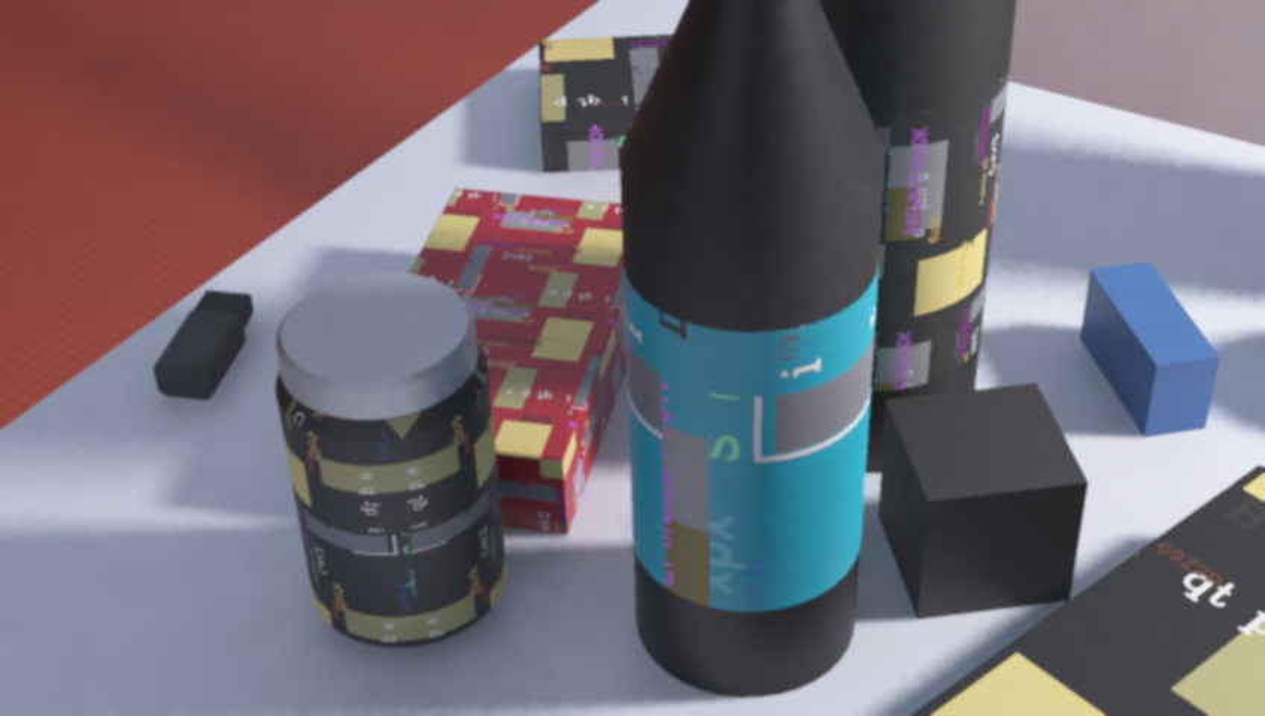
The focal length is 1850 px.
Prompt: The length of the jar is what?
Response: Roughly 126 millimetres.

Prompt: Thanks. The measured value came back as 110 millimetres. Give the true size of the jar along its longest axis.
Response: 110 millimetres.

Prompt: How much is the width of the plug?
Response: Roughly 23 millimetres.

